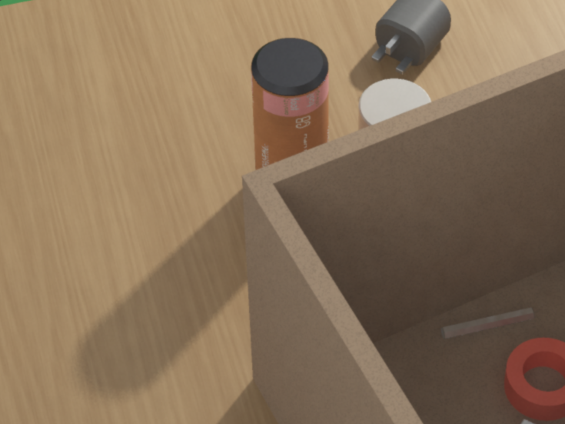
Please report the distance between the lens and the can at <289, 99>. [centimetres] 124.6cm
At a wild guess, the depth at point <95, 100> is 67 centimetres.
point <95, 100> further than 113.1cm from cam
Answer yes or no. yes
